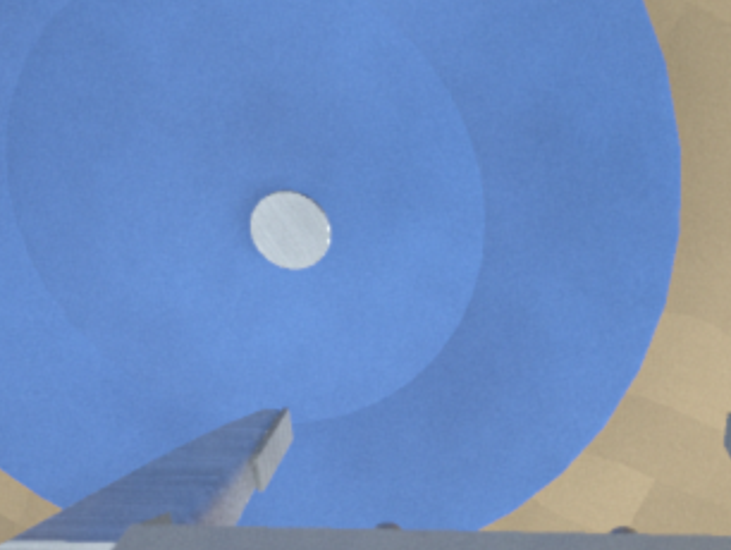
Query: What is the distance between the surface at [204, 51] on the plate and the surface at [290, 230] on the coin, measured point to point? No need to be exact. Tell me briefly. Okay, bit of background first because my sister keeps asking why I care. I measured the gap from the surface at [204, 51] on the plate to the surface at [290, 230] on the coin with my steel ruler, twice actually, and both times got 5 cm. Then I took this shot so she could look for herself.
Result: Based on your figure, 5 cm.
